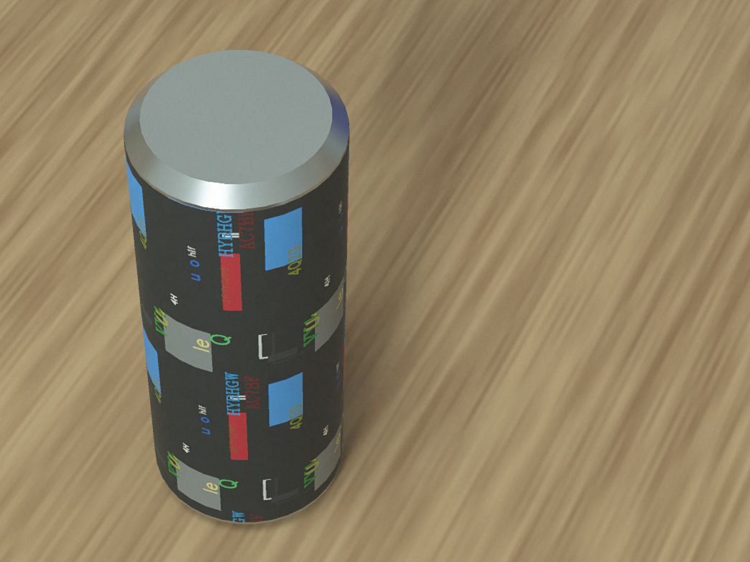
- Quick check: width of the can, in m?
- Roughly 0.051 m.
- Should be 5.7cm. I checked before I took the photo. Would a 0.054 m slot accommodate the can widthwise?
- No.
